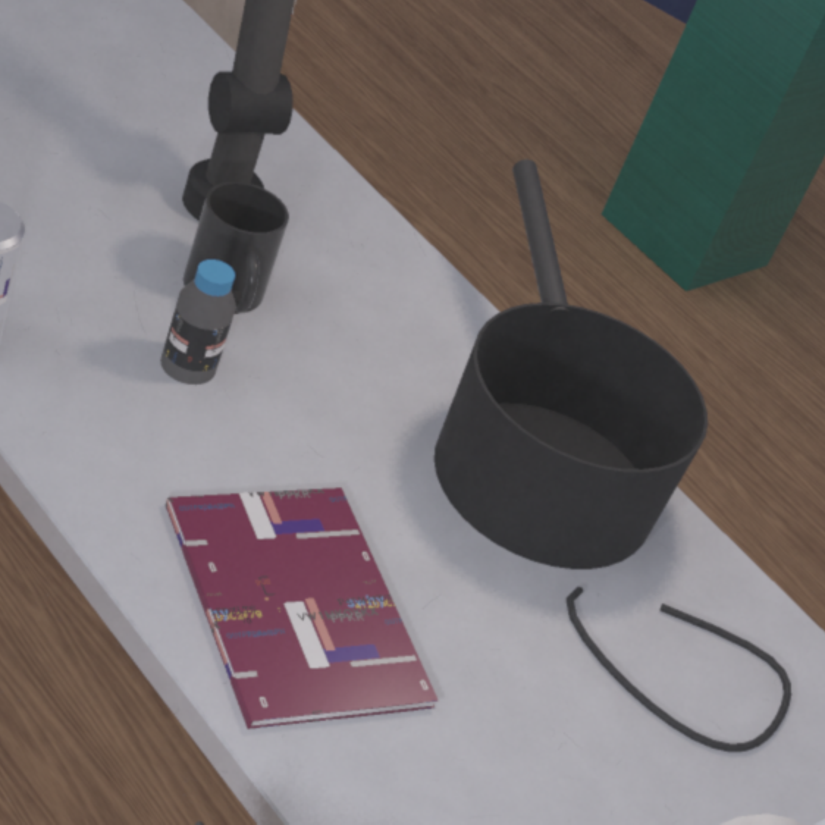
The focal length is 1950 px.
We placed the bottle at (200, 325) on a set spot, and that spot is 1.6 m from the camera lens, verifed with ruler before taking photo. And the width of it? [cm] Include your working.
Depth = 160.0 cm (your figure)
Endpoints: (173, 314), (228, 329)
Apparent size = sqrt((228 - 173)^2 + (329 - 314)^2) = 57 px
True size = depth * apparent size / focal length = 160.0 * 57 / 1950 = 4.7 cm
